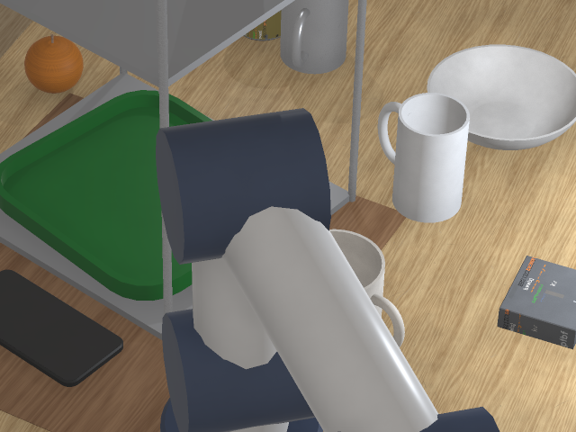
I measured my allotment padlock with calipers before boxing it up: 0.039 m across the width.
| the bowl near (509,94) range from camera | 2.3 m |
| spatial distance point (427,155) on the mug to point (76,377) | 0.4 m |
